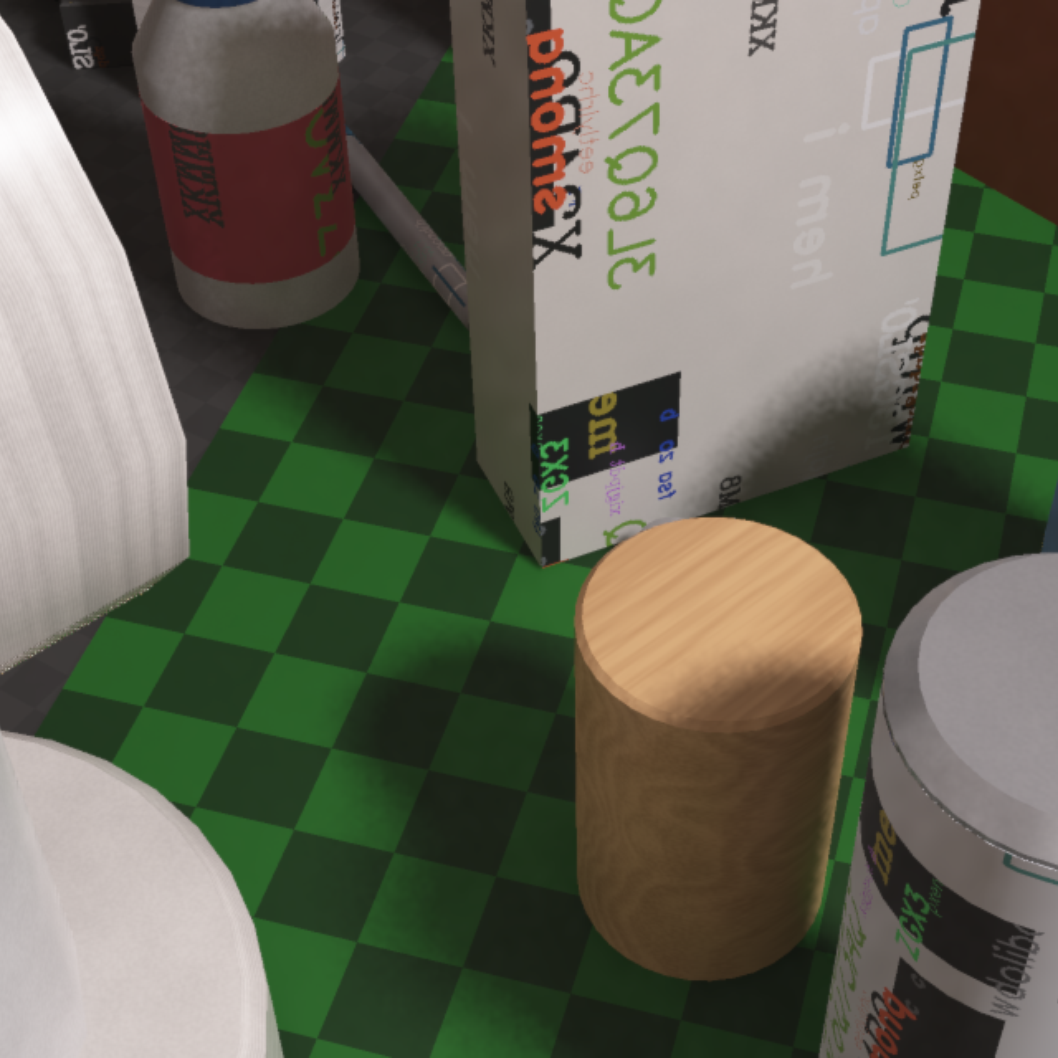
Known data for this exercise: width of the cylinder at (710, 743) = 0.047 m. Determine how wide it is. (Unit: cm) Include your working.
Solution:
Actual span ≈ 4.7 cm (your figure)
No estimate is needed, so the answer is 4.7 cm.
